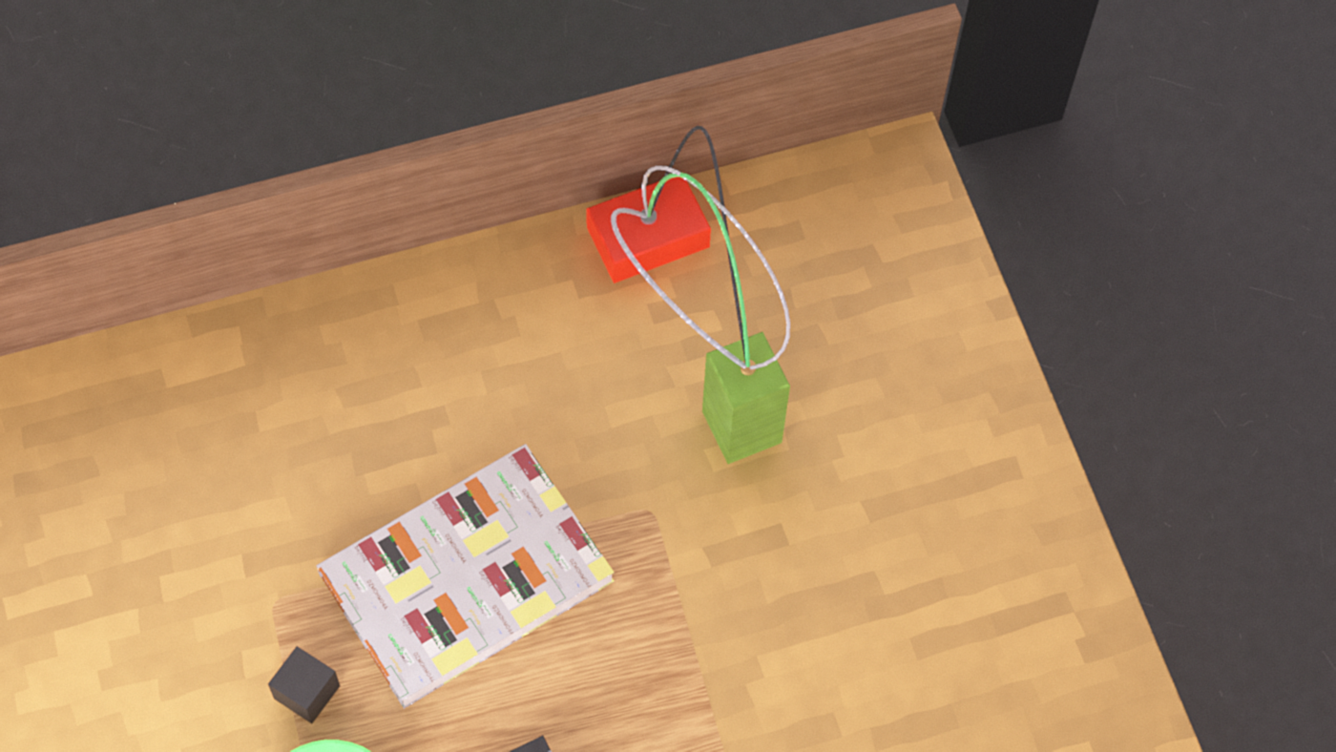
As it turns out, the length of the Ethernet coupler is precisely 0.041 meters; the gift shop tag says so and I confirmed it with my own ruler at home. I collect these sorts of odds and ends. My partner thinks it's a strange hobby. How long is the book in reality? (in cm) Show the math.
Depth ≈ 237.7 cm
Opposite edges: (358, 637), (570, 510)
Size in the image = sqrt((570 - 358)^2 + (637 - 510)^2) = 247 px
Focal length ≈ 2410 px
Real size = depth * size in the image / focal length = 237.7 * 247 / 2410 = 24.4 cm
